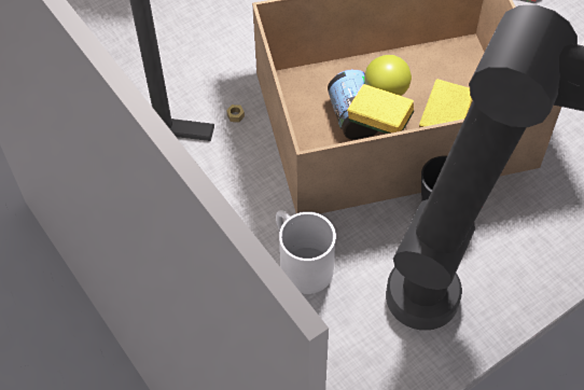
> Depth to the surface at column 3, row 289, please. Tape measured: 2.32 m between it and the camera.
2.32 m
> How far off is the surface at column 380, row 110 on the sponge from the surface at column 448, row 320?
0.33 m
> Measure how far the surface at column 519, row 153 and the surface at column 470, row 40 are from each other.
0.29 m
